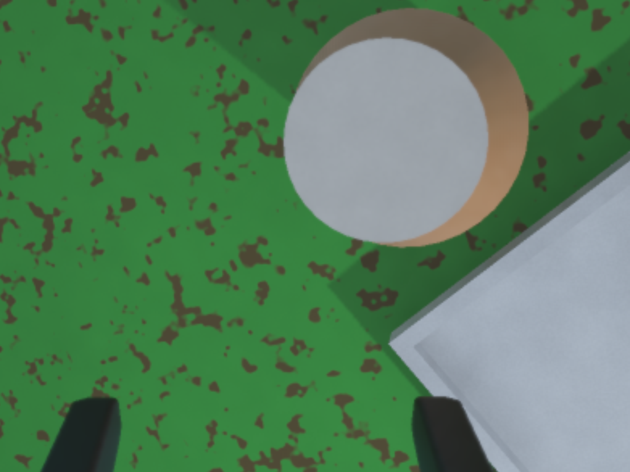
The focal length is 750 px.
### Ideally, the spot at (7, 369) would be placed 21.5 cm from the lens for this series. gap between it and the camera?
30.9 cm

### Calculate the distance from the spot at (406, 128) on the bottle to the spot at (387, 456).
20 cm

